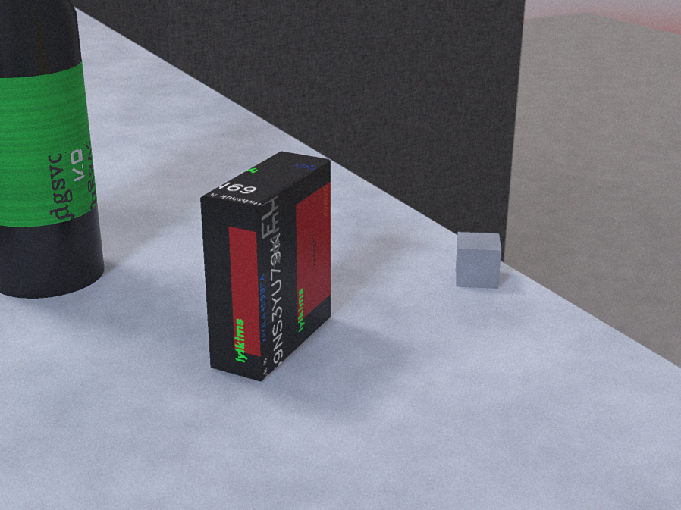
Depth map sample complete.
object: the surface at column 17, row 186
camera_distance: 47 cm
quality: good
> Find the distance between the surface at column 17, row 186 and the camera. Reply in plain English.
Depth: 47 cm.
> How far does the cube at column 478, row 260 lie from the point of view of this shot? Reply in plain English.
Depth: 50.2 cm.
